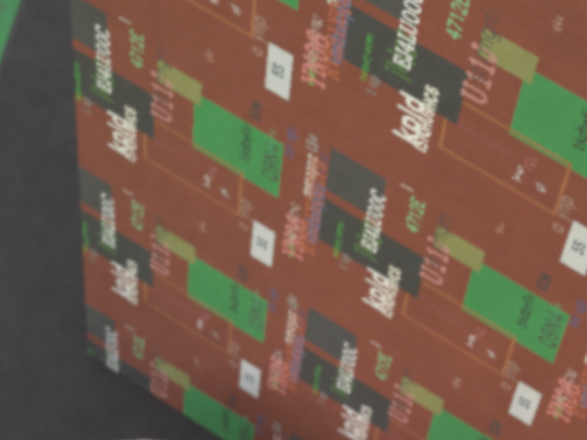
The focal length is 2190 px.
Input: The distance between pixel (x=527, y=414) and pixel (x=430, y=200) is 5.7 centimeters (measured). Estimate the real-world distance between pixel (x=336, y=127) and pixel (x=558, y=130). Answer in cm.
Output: 4.9 cm.
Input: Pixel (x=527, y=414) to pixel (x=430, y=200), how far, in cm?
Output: 5.7 cm.
